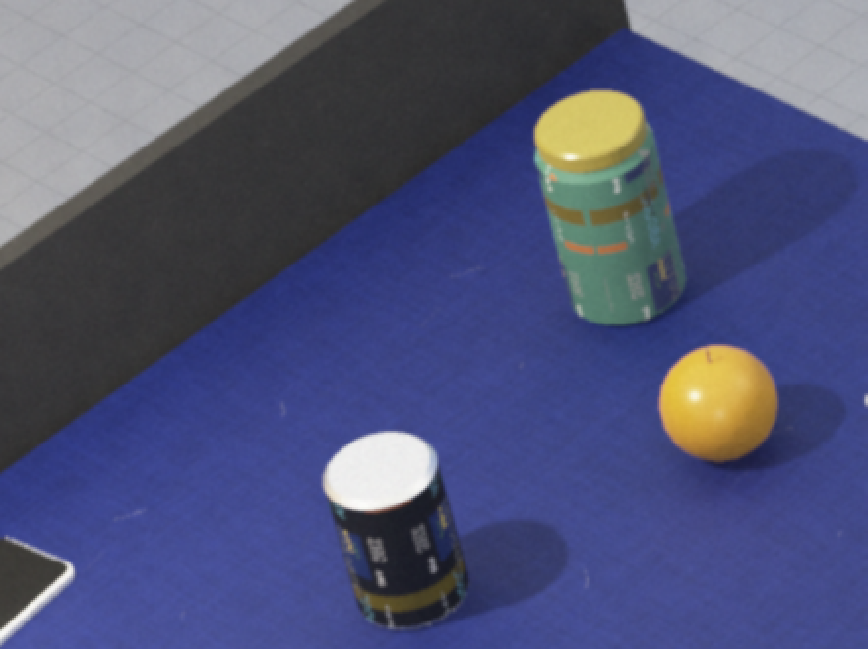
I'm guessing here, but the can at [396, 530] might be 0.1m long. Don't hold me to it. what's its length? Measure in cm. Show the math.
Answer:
Distance ~ 385.7 cm
Opposite edges: (371, 438), (422, 625)
Span in pixels = sqrt((422 - 371)**2 + (625 - 438)**2) = 194 px
Focal length ~ 6030 px
Actual span = distance * span in pixels / focal length = 385.7 * 194 / 6030 = 12.4 cm
